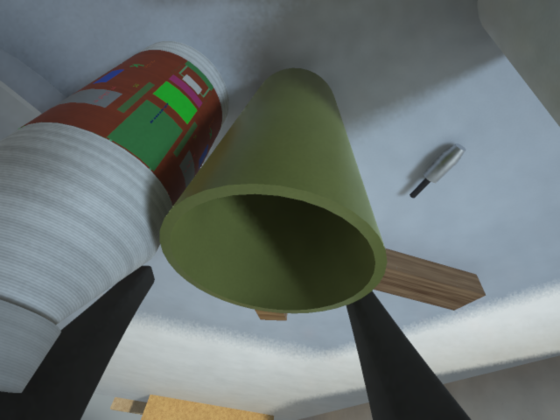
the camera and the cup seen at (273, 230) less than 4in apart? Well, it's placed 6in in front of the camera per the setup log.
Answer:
no
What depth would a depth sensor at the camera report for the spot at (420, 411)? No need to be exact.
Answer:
3in
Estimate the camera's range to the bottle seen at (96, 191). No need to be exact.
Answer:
3in
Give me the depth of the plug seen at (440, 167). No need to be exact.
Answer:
8in
